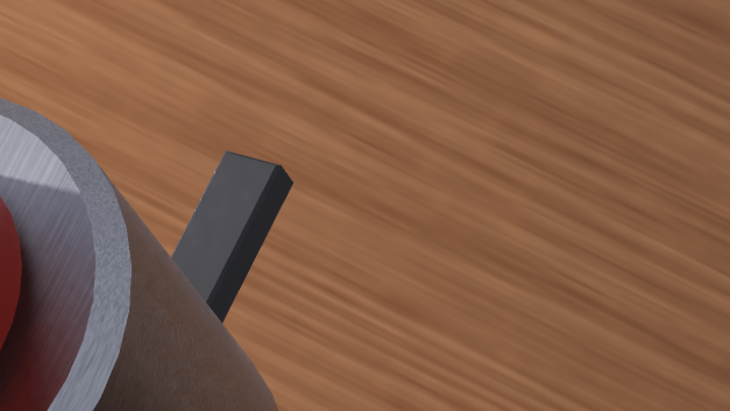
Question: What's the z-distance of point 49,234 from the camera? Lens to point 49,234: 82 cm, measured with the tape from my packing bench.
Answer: 82 cm

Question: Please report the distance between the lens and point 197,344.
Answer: around 84.2 cm

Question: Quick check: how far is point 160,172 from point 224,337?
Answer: around 49.6 cm

